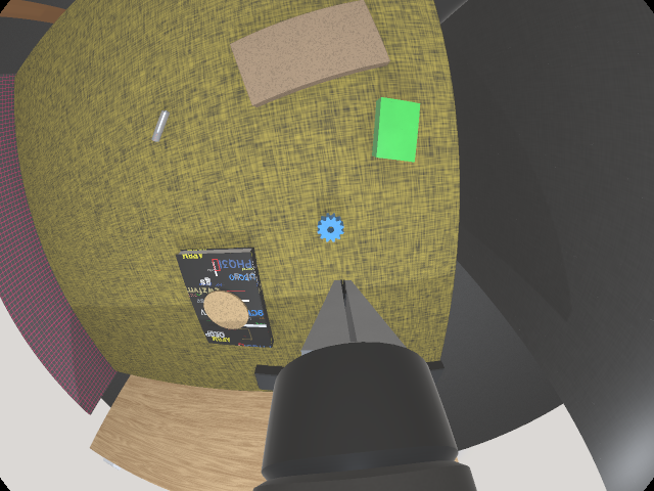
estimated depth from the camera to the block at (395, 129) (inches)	11.1
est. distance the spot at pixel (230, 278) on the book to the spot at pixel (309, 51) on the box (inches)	14.3
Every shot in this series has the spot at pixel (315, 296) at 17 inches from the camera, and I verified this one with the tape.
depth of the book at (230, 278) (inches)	15.6
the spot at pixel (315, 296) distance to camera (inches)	17
